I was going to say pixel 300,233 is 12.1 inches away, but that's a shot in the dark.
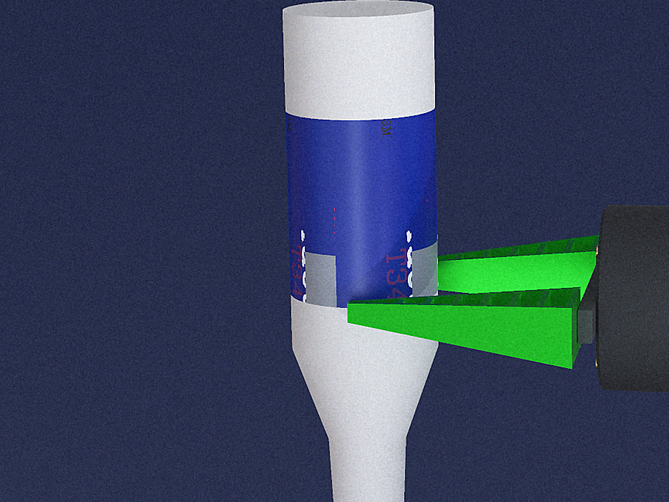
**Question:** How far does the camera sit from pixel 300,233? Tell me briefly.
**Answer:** Looks like 36.4 inches.

